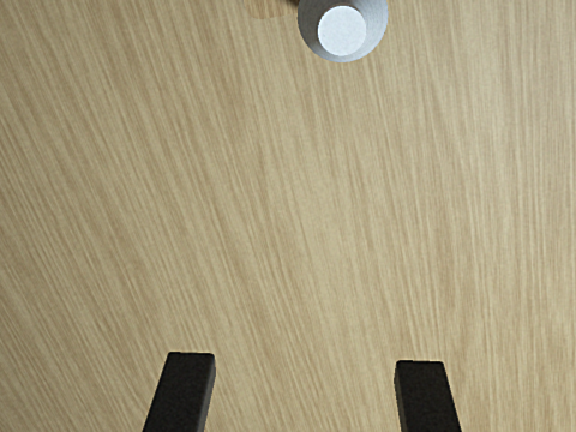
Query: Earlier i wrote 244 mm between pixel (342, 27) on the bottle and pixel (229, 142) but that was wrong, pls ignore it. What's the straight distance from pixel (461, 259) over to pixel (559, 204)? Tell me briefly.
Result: I'd say 117 mm.
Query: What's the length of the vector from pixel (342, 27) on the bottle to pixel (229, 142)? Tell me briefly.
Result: My estimate is 255 mm.
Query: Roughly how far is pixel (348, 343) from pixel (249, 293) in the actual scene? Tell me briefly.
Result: 140 mm
